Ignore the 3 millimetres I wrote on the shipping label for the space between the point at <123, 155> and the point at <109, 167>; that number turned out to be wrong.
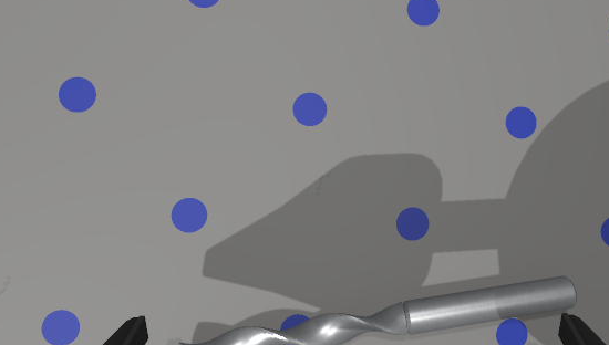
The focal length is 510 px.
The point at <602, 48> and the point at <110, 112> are 124 millimetres apart.
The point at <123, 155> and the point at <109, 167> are 4 millimetres apart.
